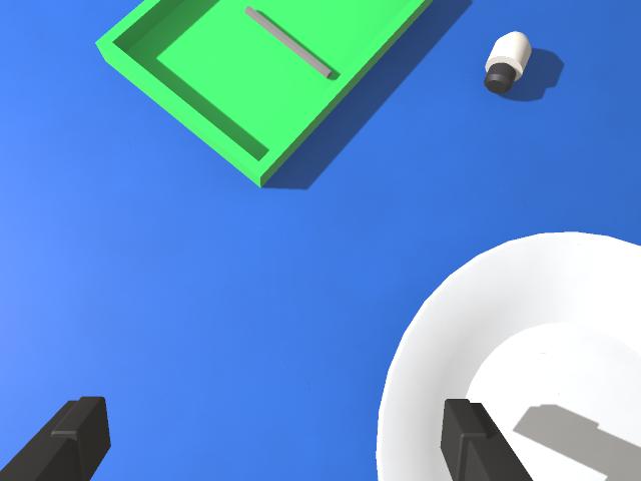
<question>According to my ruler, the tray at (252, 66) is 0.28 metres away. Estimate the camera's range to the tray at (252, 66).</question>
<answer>0.28 metres</answer>
